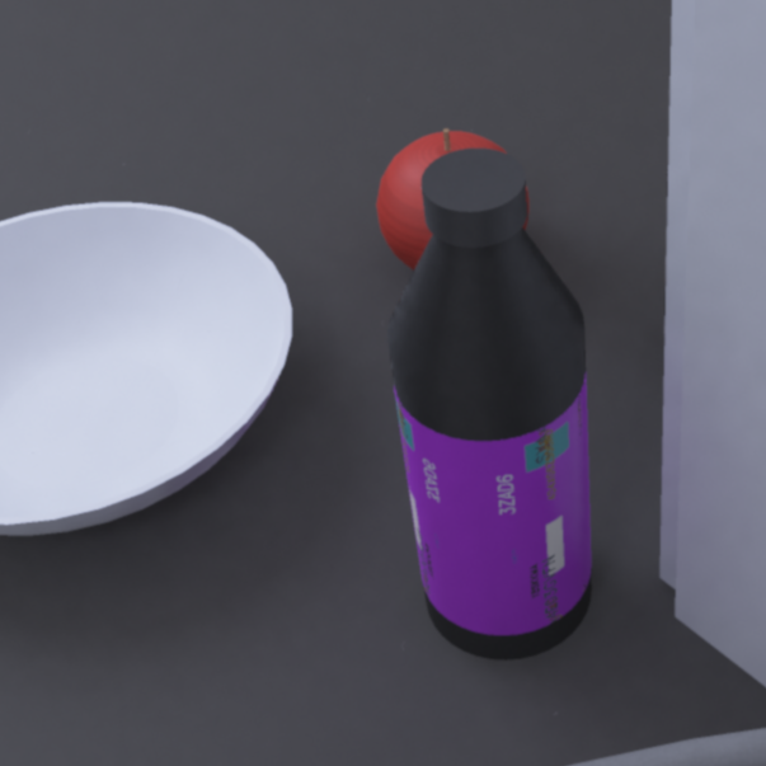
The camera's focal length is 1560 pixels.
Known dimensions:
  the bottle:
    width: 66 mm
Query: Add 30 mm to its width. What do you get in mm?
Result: 96
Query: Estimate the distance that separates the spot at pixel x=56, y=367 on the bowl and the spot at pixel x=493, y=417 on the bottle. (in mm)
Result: 309
